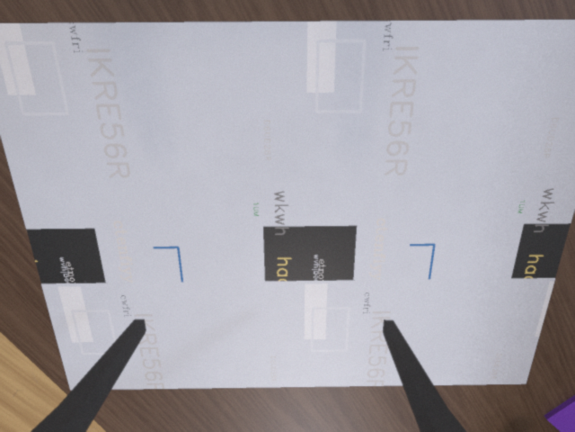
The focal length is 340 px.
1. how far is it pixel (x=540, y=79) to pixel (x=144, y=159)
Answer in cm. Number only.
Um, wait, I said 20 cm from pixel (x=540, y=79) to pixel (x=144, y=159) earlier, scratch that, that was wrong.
19.7
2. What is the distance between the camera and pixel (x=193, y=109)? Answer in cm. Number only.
16.4
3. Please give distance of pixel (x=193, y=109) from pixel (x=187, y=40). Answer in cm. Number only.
3
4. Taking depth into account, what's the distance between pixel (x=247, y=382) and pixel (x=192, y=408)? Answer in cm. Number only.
4.3
